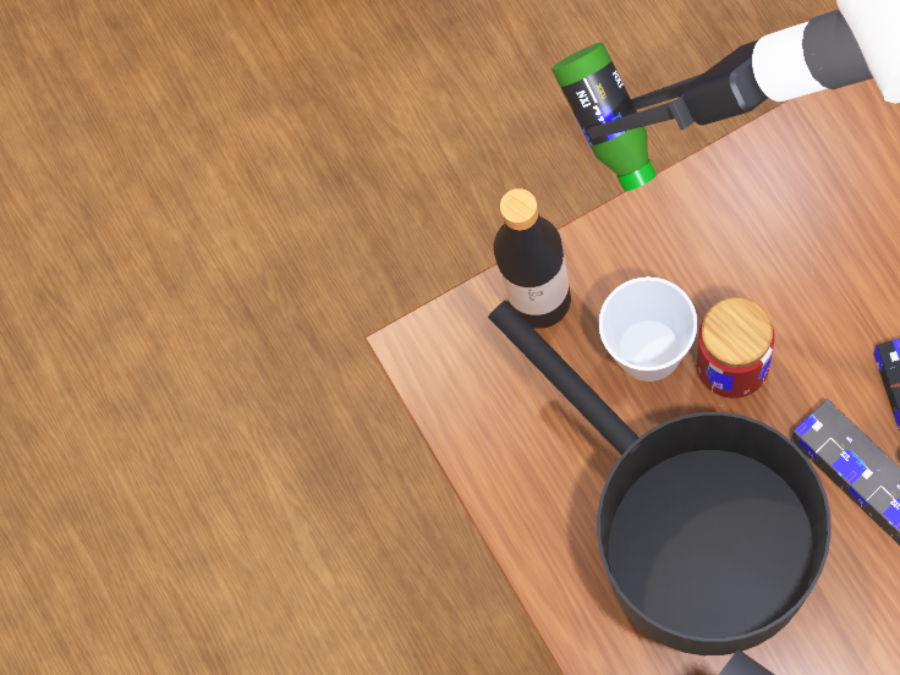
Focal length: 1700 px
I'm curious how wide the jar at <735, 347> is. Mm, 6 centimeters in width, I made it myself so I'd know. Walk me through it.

True size ≈ 6.0 cm (from the question)
So the width is 6.0 cm.
